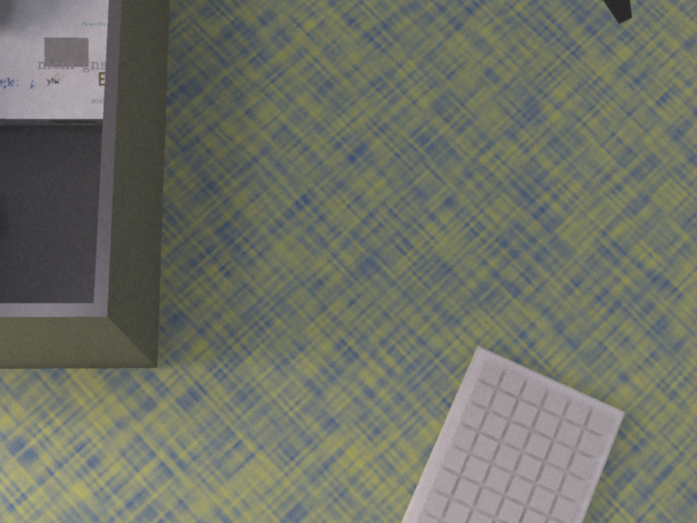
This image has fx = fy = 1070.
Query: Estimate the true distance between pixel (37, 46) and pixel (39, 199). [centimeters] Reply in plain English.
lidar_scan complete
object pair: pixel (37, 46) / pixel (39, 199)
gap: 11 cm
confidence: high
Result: From pixel (37, 46) to pixel (39, 199) it is 11 cm.
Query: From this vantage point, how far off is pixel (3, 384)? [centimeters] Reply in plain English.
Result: The camera depth at pixel (3, 384) is 73.8 cm.
